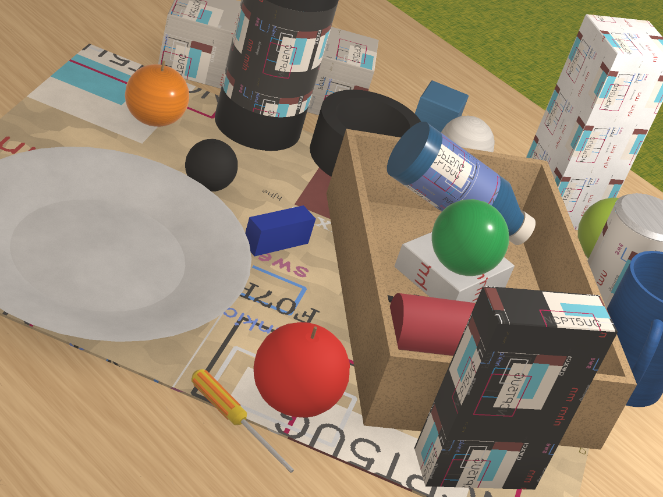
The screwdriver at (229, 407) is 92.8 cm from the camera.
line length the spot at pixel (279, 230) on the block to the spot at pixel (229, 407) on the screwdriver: 21.3 cm.
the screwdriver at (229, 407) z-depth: 92.8 cm.
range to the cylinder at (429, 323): 101.5 cm.
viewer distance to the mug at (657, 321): 100.3 cm.
